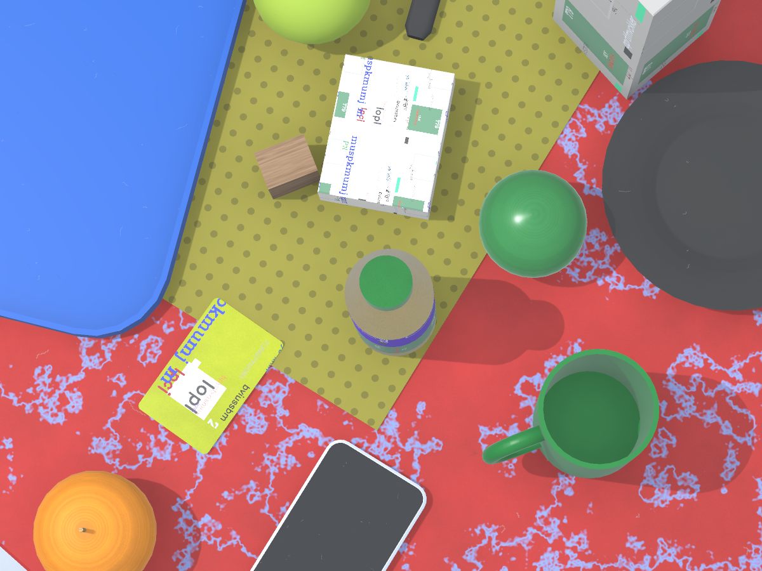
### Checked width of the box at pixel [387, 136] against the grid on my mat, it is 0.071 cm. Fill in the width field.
0.071 cm can't be right. It looks like about 0.071 meters.

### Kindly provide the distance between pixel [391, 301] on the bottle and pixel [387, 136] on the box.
0.166 meters

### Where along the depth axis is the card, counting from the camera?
1.254 meters

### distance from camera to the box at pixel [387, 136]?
1.245 meters

